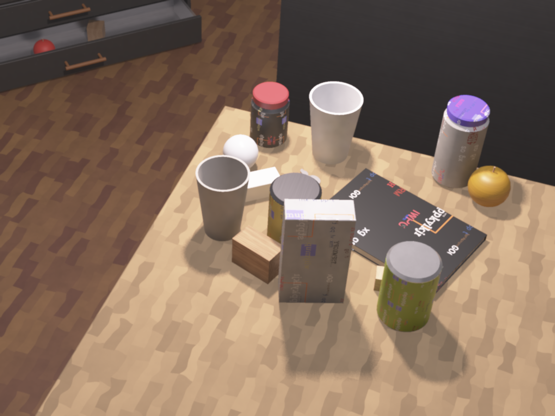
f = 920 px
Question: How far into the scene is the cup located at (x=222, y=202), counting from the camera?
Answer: Close to 51.3 inches.

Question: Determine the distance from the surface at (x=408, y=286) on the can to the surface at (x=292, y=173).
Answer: Roughly 9.7 inches.

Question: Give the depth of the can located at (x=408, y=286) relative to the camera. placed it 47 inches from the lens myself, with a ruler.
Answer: 47 inches, as you mentioned.

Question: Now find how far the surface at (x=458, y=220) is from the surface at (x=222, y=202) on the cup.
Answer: I get 14.5 inches.

